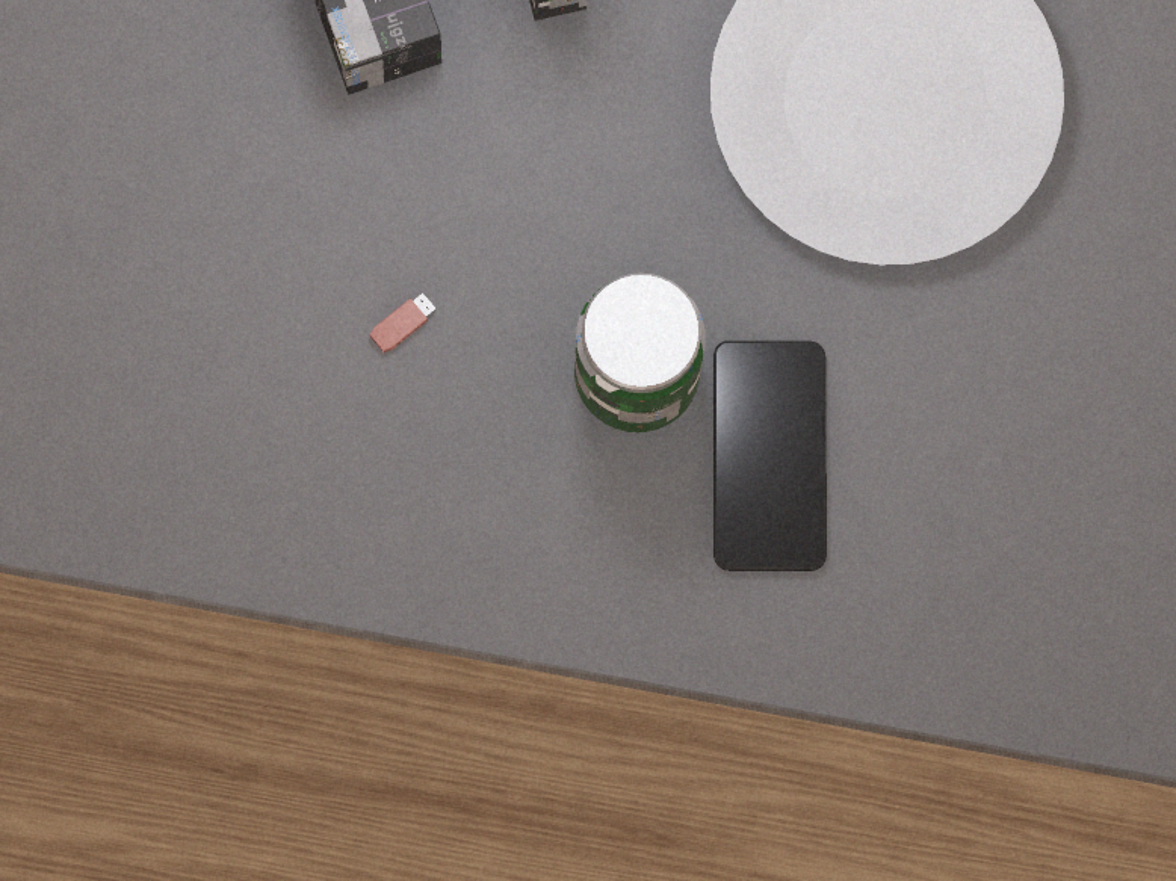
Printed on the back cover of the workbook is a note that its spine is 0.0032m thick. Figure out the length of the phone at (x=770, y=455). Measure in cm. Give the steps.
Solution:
Depth ≈ 387.7 cm
Edges: (770, 340), (770, 570)
Size in pixels = 570 - 340 = 230 px
Focal length ≈ 5680 px
Real size = depth × size in pixels / focal length = 387.7 × 230 / 5680 = 15.7 cm
